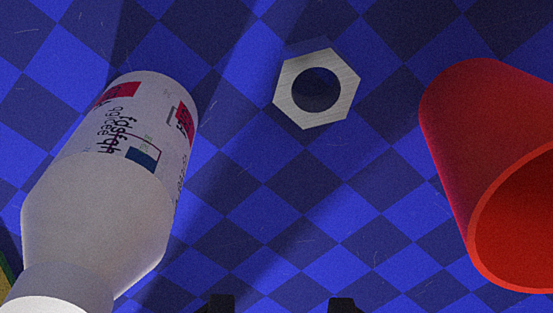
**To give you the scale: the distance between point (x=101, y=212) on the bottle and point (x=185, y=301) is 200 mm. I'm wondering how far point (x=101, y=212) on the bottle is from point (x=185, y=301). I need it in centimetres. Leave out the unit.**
20

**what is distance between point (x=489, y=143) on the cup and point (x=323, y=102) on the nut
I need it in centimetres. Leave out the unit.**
8.6

